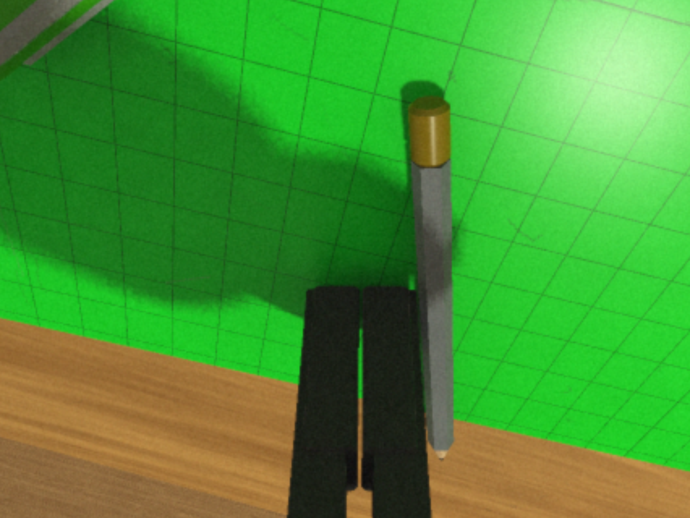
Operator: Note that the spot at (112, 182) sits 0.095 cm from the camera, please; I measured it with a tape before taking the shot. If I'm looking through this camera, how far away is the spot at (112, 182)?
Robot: It looks closer to 13.8 cm, so I'd double-check that 0.095 cm.
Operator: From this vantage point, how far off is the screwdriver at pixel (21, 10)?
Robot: Around 9.7 cm
